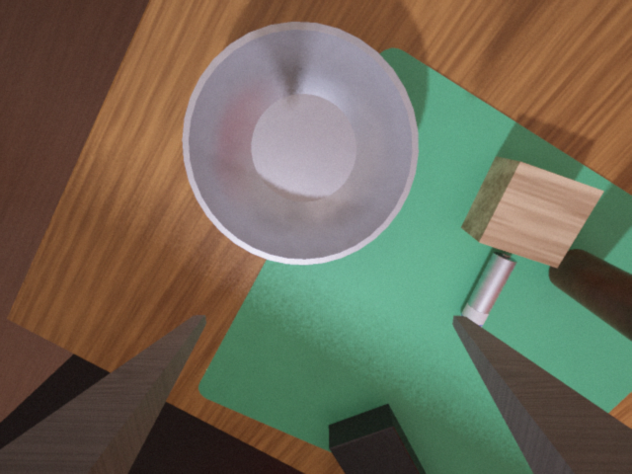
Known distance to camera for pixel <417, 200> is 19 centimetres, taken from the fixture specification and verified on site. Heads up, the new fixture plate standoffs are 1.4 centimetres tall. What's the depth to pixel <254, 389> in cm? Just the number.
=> 23.4
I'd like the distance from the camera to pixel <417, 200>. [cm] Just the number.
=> 19
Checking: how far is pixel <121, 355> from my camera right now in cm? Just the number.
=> 22.9
